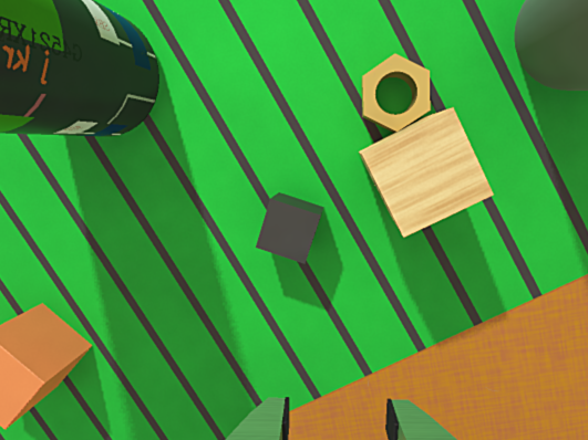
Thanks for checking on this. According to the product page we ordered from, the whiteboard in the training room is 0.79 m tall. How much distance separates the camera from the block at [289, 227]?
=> Approx. 0.16 m.
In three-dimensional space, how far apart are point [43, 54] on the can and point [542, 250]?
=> Approx. 0.2 m.
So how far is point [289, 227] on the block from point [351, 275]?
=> Approx. 0.04 m.
